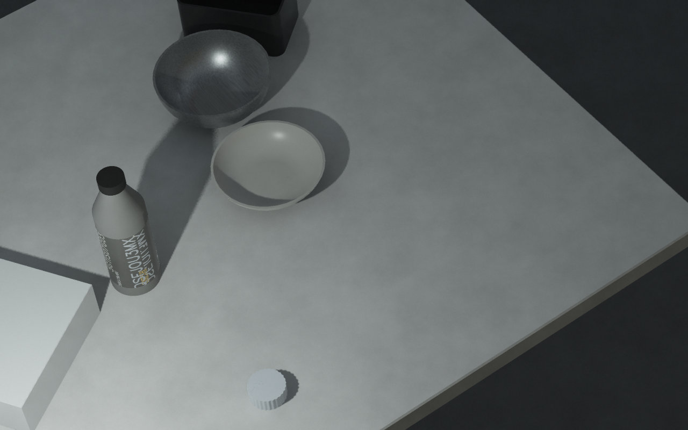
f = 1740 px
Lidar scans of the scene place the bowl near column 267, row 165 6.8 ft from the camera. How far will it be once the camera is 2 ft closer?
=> 4.8 ft
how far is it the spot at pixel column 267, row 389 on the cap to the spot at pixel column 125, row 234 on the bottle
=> 0.7 ft
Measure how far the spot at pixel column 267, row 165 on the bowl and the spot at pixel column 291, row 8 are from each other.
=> 0.8 ft
